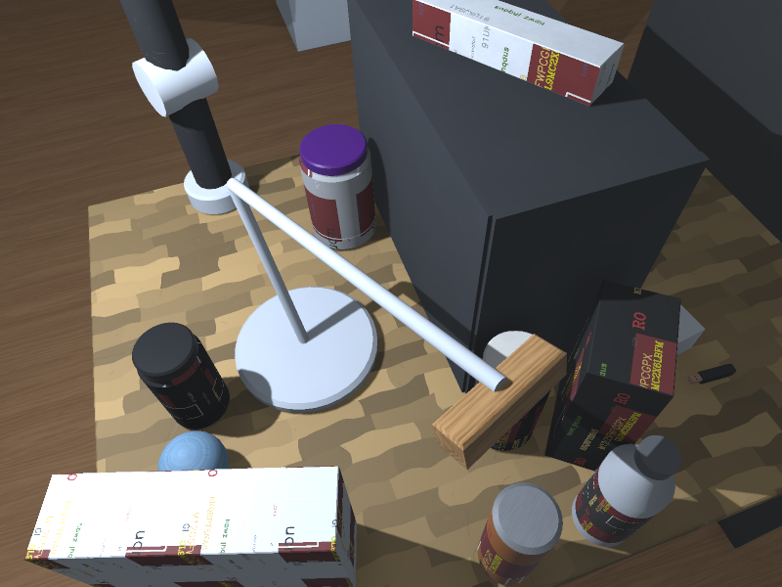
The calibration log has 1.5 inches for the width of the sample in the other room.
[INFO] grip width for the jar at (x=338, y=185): 3.2 inches
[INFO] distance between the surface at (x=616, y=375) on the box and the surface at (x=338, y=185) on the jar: 14.9 inches
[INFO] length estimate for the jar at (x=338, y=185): 6.2 inches
